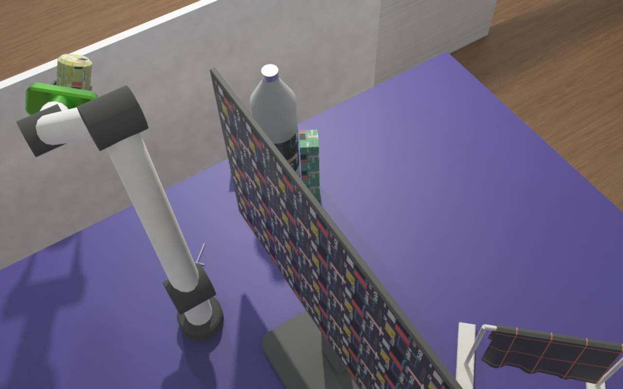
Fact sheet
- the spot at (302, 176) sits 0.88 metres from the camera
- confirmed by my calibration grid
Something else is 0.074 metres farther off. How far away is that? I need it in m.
0.954 metres
